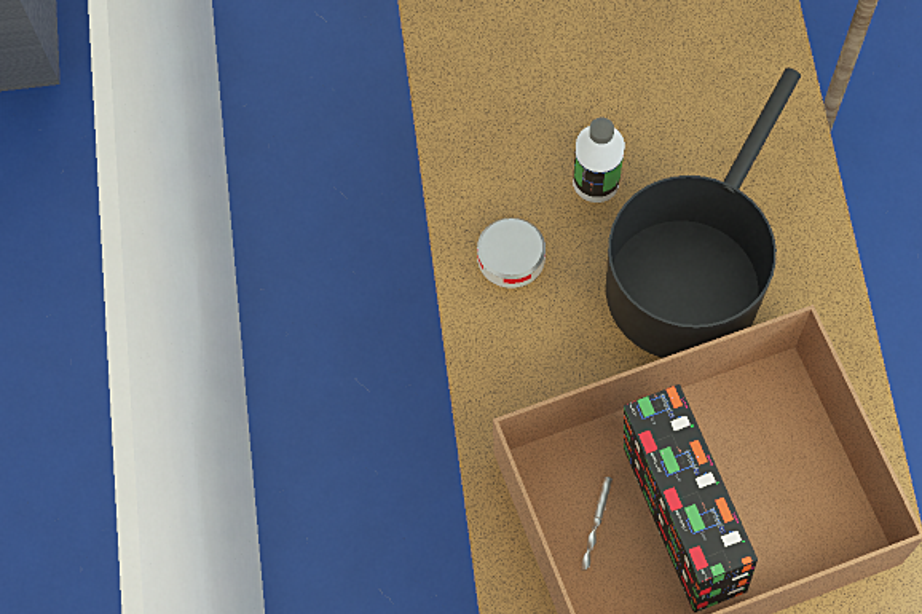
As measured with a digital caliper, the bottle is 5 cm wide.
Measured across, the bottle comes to 5 cm.
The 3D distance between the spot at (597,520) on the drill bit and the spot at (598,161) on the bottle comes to 39 cm.
